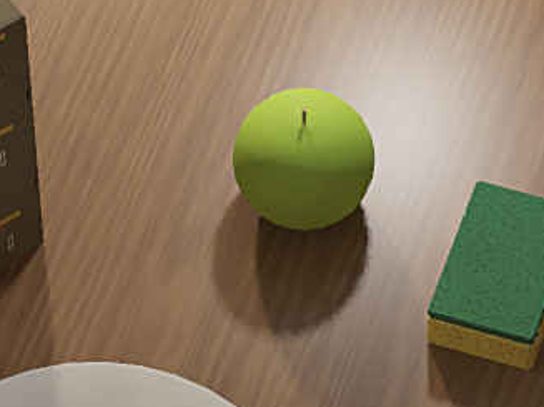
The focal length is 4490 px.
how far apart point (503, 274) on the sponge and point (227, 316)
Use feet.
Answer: 0.5 ft
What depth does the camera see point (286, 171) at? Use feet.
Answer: 7.9 ft
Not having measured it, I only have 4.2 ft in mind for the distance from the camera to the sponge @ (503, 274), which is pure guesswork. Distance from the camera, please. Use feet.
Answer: 7.9 ft
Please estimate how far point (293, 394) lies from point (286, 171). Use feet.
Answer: 0.4 ft
